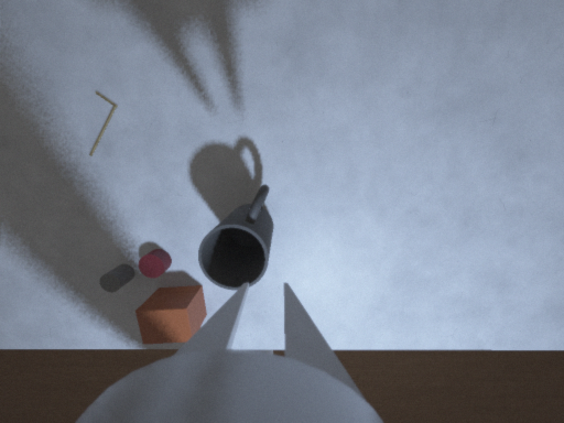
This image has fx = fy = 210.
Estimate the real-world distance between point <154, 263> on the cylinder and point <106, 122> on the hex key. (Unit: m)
0.193 m
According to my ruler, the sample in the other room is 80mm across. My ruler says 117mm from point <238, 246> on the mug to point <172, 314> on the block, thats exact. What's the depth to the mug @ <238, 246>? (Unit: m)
0.296 m
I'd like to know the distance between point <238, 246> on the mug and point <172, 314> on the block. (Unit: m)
0.117 m
